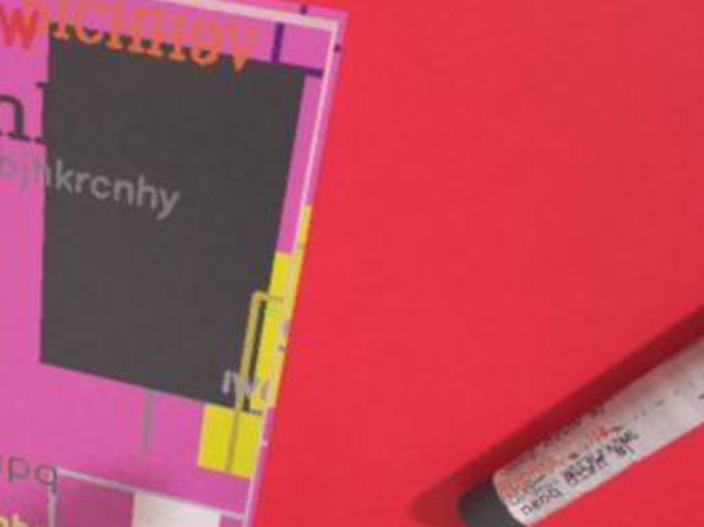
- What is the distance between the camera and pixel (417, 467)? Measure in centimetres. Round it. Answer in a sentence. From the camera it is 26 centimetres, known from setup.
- It's 26 centimetres away.
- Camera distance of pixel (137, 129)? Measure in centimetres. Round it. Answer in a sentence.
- The camera is 19 centimetres from pixel (137, 129).
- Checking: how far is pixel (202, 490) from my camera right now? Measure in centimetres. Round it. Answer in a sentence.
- The camera is 22 centimetres from pixel (202, 490).
